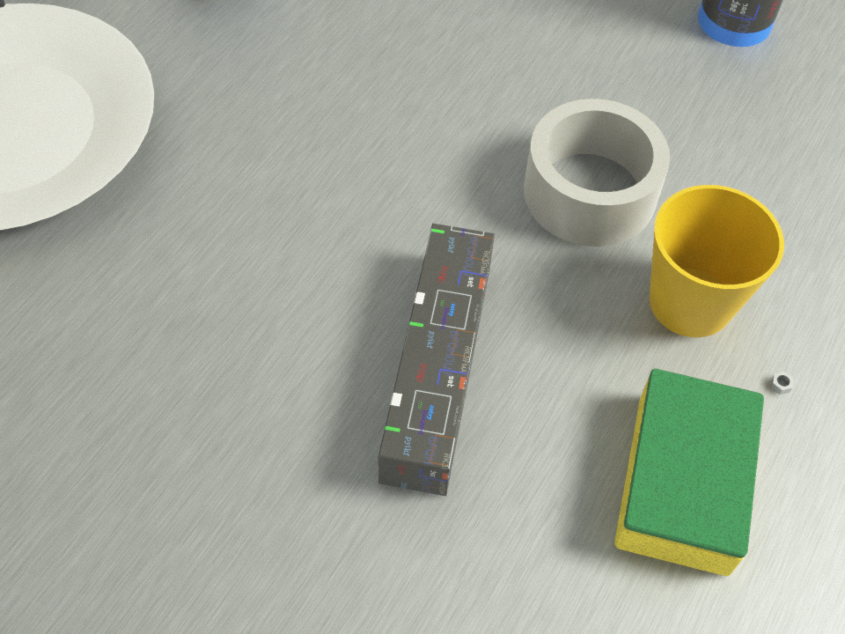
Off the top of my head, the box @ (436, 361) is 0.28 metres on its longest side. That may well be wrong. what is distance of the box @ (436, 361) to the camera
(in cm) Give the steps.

True size: about 18.2 cm
Opposite edges: (409, 489), (459, 228)
Size in the image = sqrt((459 - 409)^2 + (489 - 228)^2) = 266 px
Focal length: about 1100 px
Distance = focal length * true size / size in the image = 1100 * 18.2 / 266 = 75.3 cm
